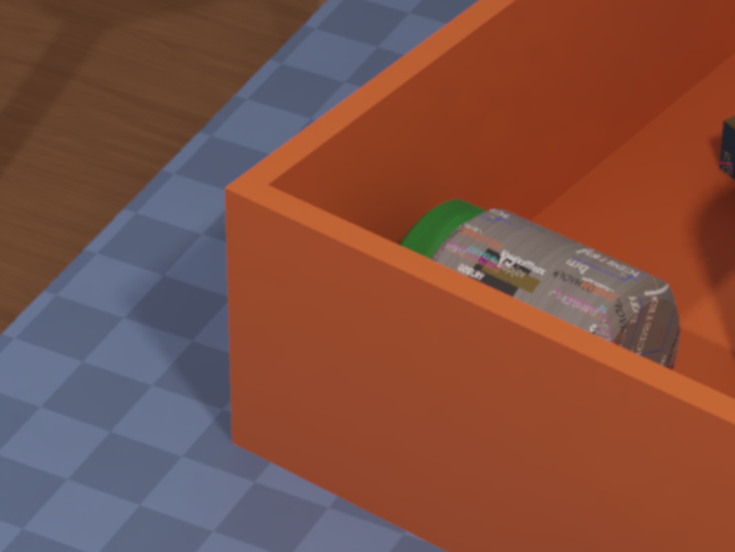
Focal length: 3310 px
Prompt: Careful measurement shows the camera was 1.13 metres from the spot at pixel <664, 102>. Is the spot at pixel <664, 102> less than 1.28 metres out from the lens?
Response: Yes

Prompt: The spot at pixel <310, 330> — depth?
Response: 0.95 metres

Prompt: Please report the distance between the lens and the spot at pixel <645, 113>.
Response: 1.12 metres

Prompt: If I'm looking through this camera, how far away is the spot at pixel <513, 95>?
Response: 1.04 metres

